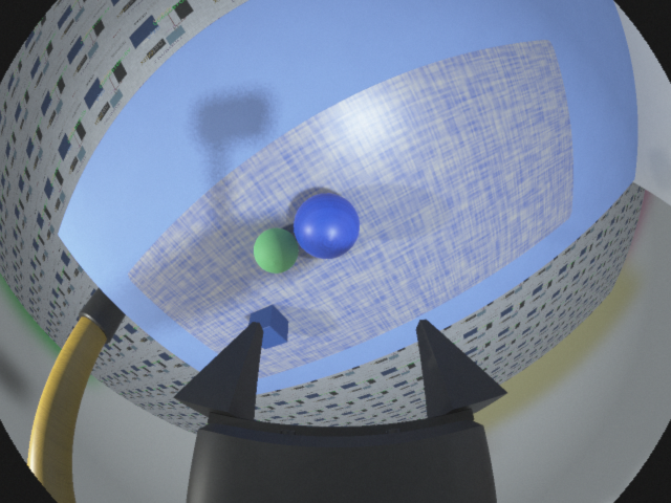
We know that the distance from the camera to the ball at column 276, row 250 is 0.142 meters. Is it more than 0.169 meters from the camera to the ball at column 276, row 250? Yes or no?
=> no
